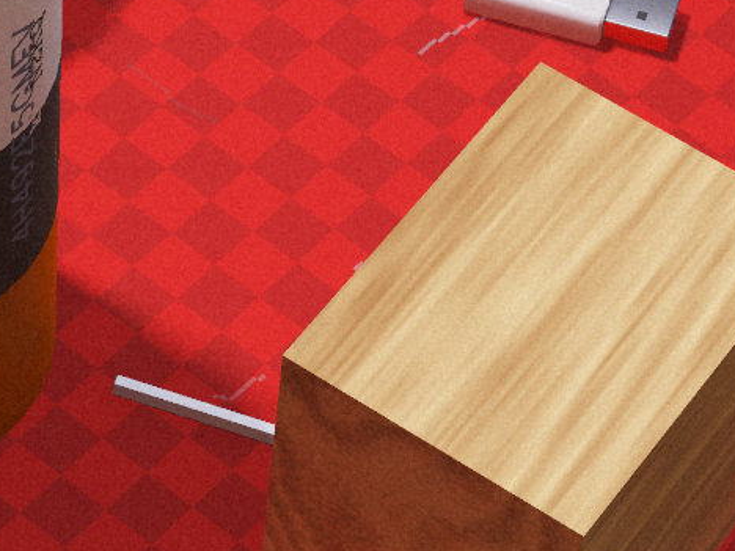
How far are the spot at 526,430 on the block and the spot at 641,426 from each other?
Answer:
About 1.6 centimetres
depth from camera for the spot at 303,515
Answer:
About 55.5 centimetres
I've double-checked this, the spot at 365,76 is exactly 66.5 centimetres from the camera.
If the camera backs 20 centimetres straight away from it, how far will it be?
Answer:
86.5 centimetres
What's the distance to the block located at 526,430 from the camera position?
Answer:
About 52.4 centimetres
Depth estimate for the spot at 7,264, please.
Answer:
About 57.5 centimetres
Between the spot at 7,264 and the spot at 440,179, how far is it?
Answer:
About 7.3 centimetres
